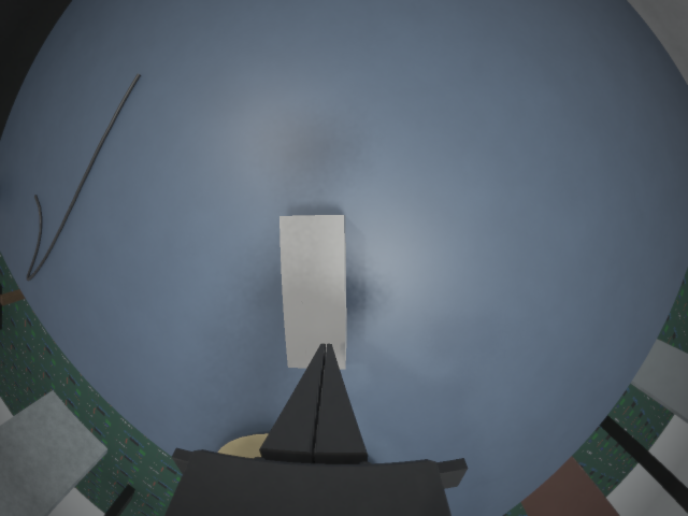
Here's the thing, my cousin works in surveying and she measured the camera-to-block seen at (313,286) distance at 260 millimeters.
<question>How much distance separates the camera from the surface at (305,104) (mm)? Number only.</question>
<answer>299</answer>
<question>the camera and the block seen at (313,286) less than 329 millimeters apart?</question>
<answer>Yes.</answer>
